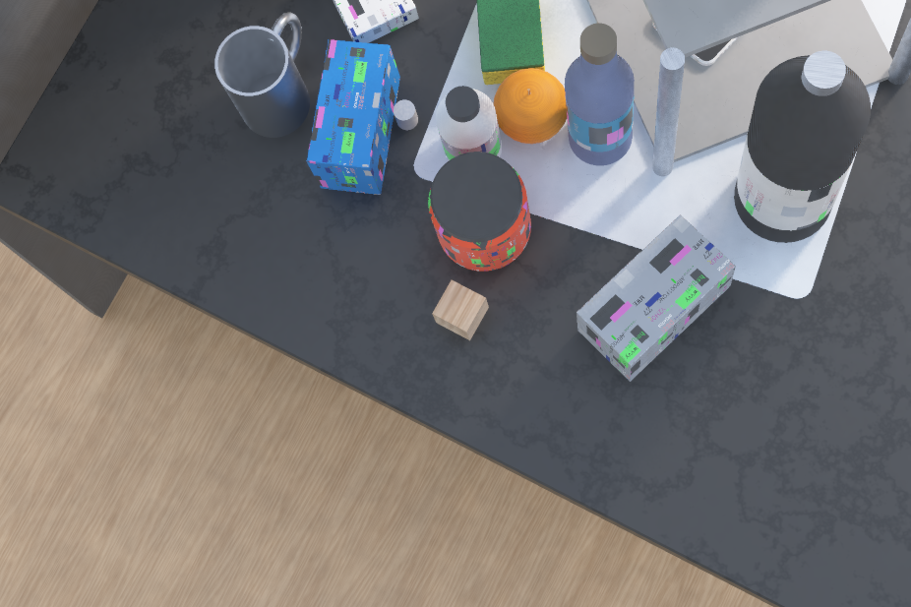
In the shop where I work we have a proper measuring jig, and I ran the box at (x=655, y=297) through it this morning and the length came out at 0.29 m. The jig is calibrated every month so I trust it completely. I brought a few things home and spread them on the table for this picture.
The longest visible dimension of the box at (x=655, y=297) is 0.29 m.
